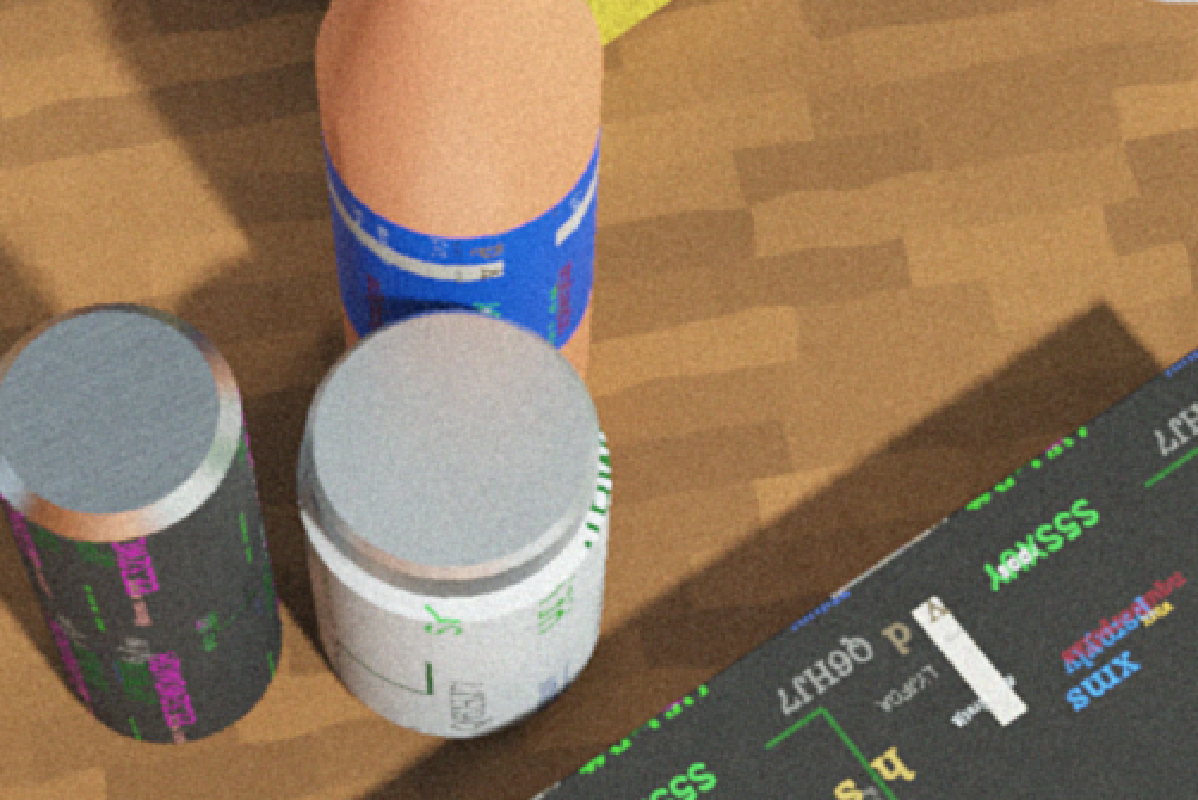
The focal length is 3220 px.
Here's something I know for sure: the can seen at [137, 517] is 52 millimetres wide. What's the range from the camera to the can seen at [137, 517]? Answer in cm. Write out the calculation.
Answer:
True size = 5.2 cm (your figure)
Edge pixels: (24, 566), (254, 480)
Apparent size = √((254 − 24)² + (566 − 480)²) = 246 px
Depth = focal length × true size / apparent size = 3220 × 5.2 / 246 = 68.1 cm
